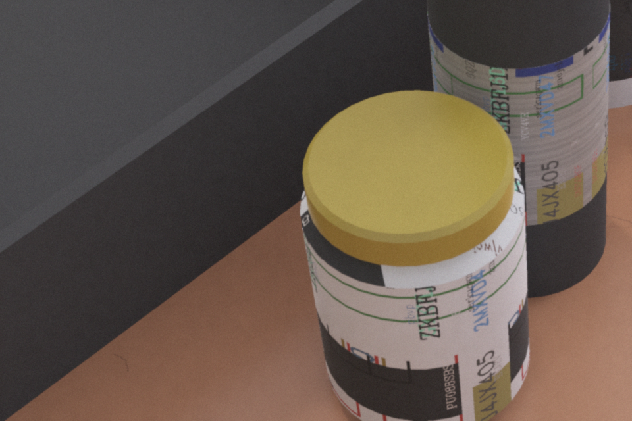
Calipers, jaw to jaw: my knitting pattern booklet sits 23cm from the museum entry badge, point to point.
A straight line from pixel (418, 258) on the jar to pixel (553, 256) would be 10.8cm long.
